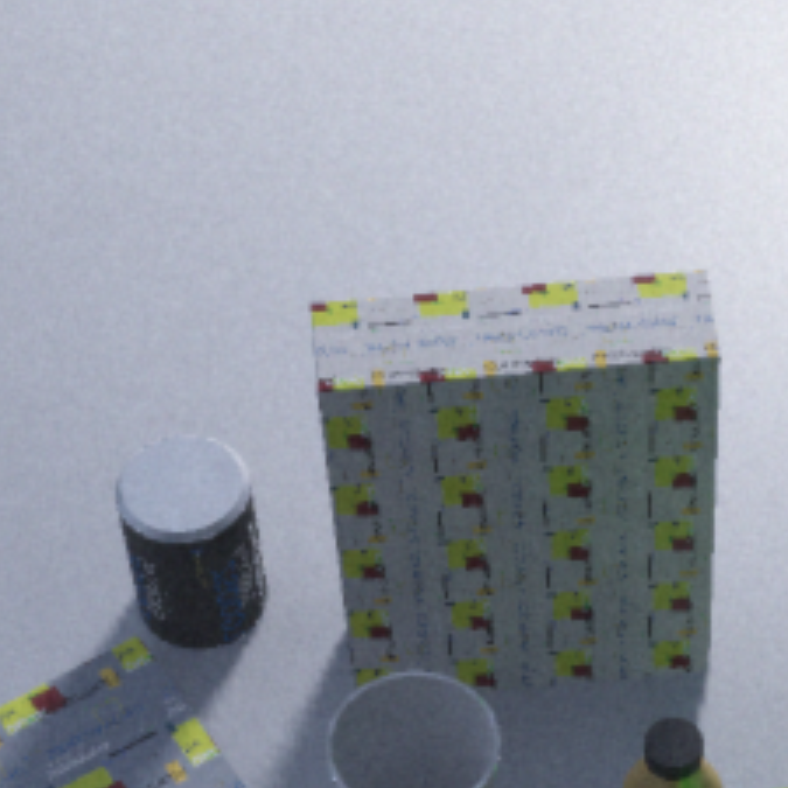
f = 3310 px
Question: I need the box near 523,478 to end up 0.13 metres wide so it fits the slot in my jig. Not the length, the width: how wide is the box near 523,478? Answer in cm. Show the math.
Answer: Depth ≈ 170.8 cm
Endpoints: (333, 502), (717, 469)
Size in the image = √((717 − 333)² + (502 − 469)²) = 385 px
Physical size = depth × size in the image / focal length = 170.8 × 385 / 3310 = 19.9 cm
